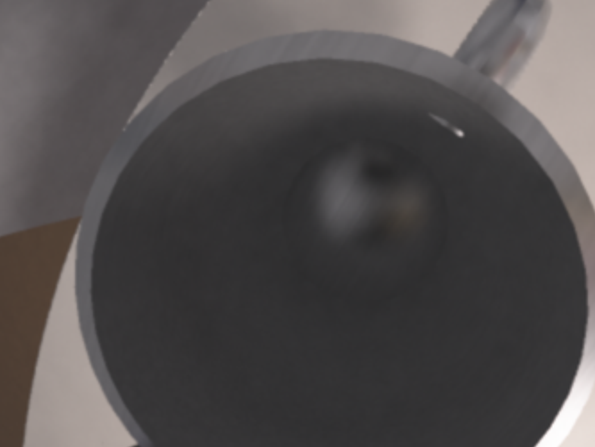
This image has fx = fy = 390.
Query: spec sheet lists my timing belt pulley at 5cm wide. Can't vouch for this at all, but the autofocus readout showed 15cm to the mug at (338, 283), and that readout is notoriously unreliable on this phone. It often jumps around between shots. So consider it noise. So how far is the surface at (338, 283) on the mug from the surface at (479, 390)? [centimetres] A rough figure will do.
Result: 9
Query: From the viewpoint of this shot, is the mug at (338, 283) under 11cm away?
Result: no
